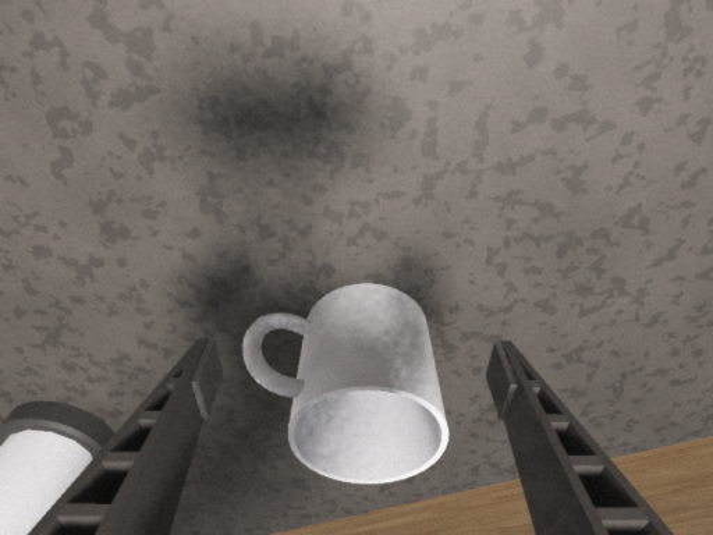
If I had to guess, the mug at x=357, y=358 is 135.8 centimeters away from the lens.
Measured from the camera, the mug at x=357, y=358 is 21.7 centimeters away.
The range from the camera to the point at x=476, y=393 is 32.9 centimeters.
